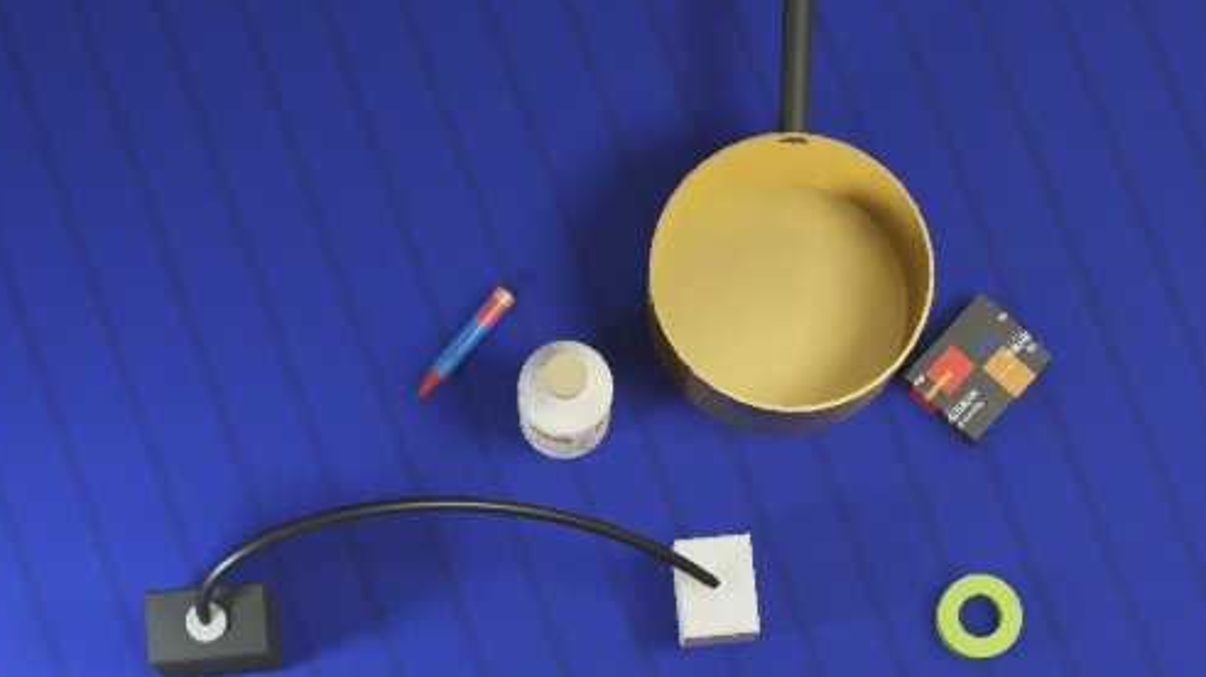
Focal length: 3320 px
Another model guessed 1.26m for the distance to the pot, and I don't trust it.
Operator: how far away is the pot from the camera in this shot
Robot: Looks like 2.44m.
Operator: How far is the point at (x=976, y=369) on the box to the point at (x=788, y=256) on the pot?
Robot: Close to 0.16m.
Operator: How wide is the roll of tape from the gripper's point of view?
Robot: Probably around 0.06m.
